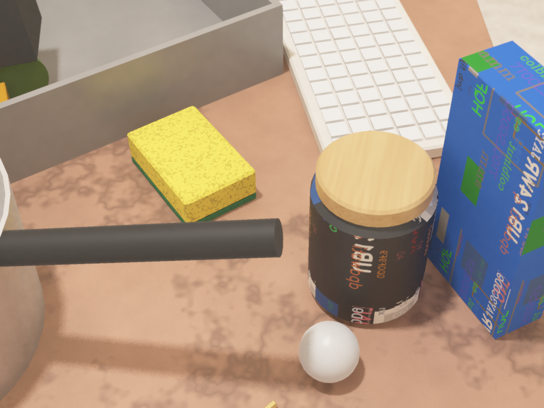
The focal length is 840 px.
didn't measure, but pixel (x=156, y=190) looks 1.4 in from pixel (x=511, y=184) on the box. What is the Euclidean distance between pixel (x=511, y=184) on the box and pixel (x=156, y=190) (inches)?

~11.7 in

